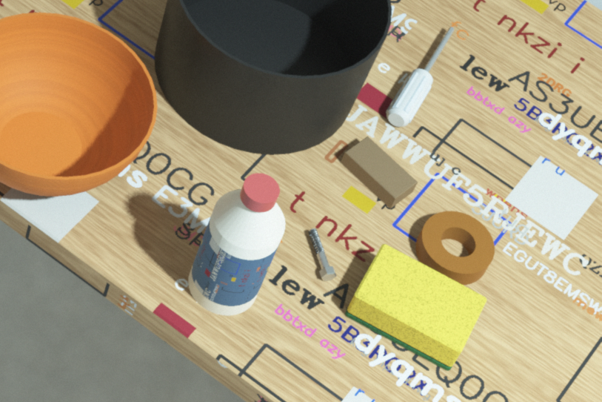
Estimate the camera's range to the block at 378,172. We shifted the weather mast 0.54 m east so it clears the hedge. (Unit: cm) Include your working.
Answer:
Real size ≈ 6.8 cm
Opposite edges: (352, 147), (405, 197)
Size in the image = √((405 - 352)² + (197 - 147)²) = 73 px
Focal length ≈ 1890 px
Depth = focal length × real size / size in the image = 1890 × 6.8 / 73 = 176.1 cm
